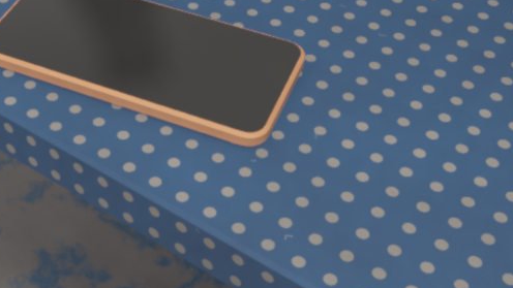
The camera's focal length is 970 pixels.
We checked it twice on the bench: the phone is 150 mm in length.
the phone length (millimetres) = 150
